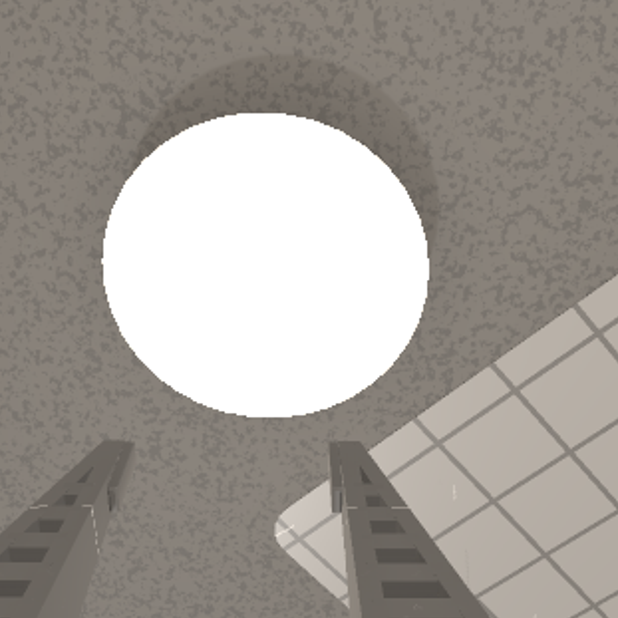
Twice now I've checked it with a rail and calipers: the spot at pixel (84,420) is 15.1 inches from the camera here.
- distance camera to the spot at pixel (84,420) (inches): 15.1
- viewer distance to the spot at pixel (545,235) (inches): 13.3
